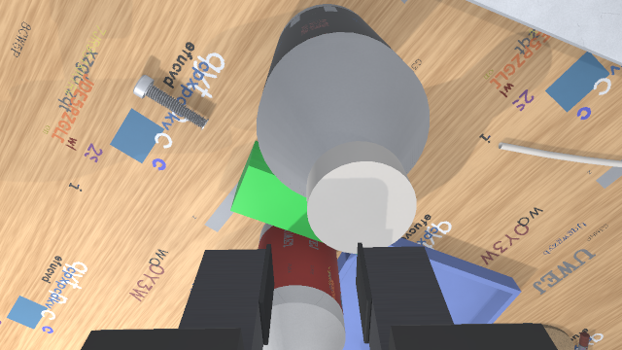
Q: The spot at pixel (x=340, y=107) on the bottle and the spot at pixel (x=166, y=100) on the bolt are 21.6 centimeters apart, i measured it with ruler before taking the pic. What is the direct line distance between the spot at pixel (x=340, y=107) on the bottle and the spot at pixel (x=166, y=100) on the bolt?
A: 21.6 centimeters
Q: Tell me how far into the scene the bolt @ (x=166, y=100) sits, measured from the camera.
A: roughly 31.9 centimeters
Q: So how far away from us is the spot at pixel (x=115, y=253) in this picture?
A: roughly 40.5 centimeters
